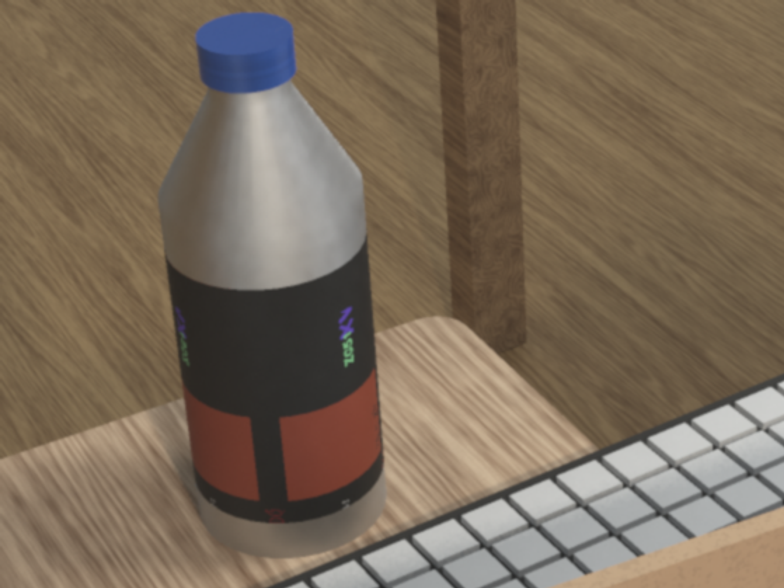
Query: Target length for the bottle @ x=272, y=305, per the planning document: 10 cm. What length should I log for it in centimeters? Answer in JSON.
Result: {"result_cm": 18.5}
